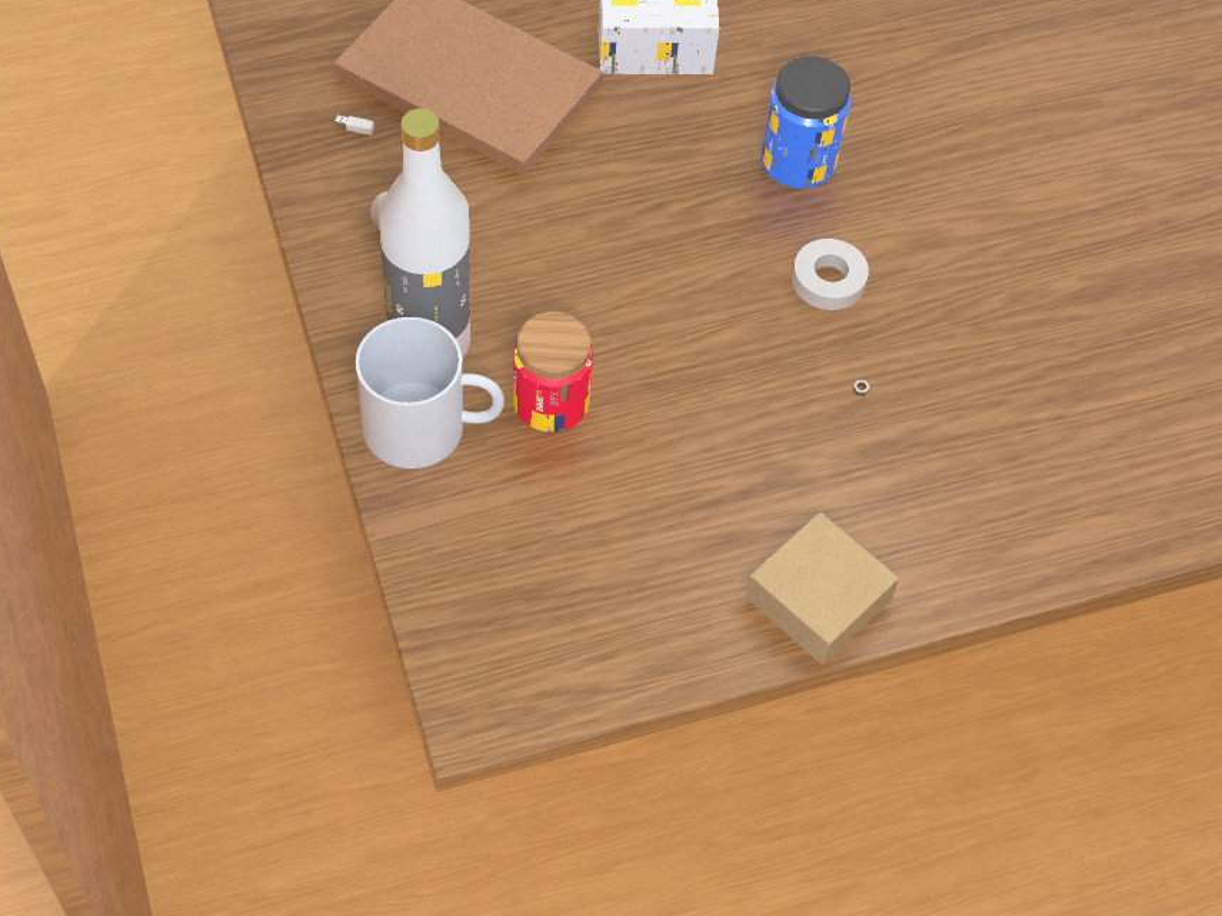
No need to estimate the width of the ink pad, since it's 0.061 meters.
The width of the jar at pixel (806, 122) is 0.07 meters.
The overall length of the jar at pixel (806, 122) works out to 0.13 meters.
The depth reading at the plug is 1.98 meters.
